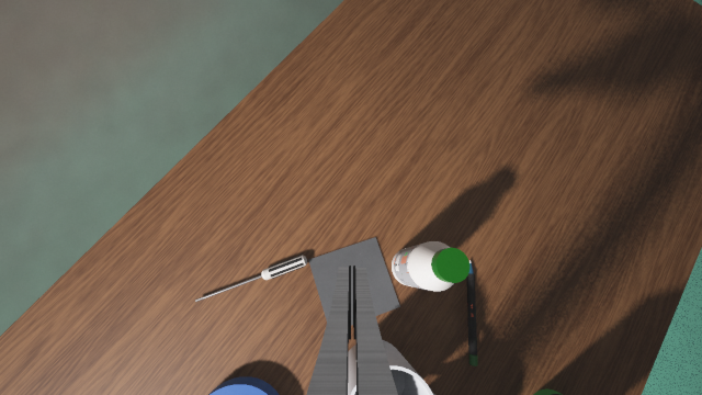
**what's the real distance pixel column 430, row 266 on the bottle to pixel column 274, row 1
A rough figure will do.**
54 cm

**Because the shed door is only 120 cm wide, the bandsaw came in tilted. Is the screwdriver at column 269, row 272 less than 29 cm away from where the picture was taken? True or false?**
false

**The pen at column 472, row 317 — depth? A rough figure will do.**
37 cm

